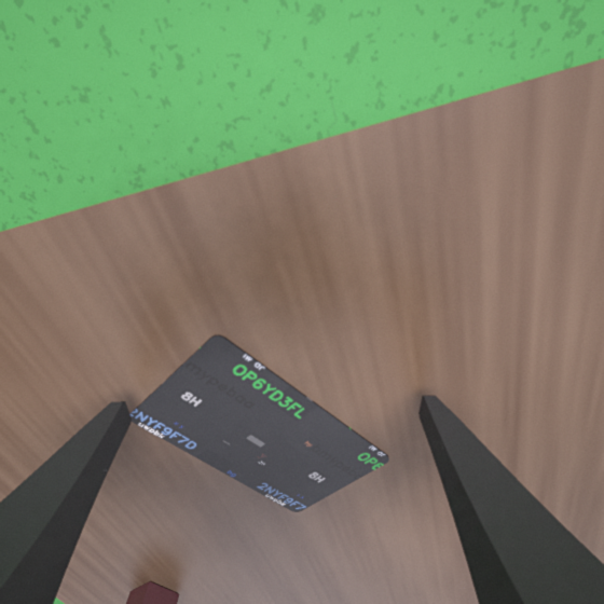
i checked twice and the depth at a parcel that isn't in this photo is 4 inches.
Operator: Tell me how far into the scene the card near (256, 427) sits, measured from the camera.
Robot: 5.3 inches
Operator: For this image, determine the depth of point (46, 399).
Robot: 5.1 inches
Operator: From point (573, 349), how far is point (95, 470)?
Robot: 5.8 inches
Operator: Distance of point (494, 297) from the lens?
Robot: 4.1 inches
